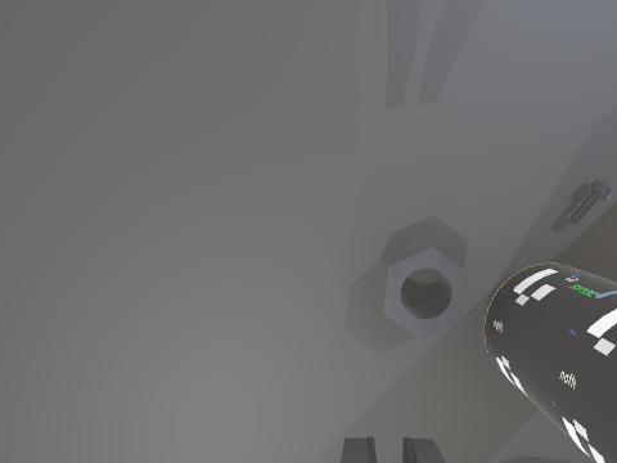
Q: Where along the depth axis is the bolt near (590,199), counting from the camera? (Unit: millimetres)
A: 241mm.
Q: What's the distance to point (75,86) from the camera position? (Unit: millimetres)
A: 232mm.
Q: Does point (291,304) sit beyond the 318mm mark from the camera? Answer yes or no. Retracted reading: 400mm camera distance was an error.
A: No.
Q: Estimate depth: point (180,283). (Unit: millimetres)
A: 246mm.
